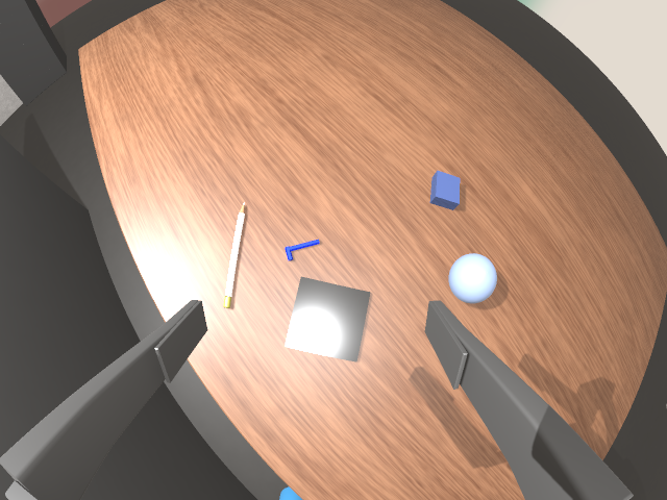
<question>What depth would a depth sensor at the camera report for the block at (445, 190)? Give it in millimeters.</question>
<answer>346 millimeters</answer>
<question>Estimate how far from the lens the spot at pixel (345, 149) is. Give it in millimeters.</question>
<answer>373 millimeters</answer>
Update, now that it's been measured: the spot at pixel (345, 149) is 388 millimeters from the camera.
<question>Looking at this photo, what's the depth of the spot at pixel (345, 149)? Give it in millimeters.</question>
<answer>388 millimeters</answer>
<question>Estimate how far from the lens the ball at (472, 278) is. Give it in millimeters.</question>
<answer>288 millimeters</answer>
